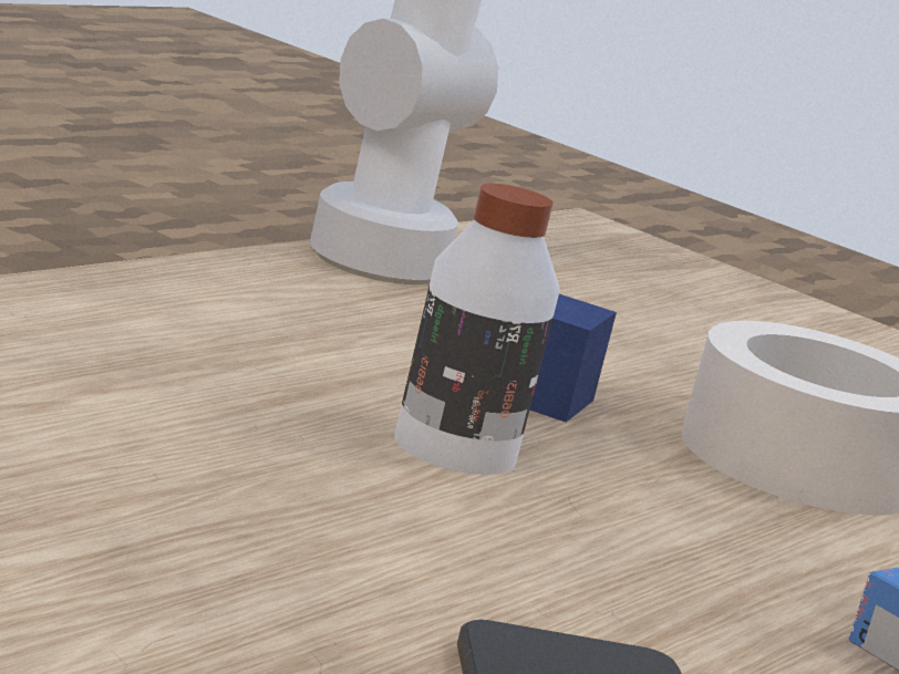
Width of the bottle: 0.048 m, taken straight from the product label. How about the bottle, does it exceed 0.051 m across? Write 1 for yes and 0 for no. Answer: 0
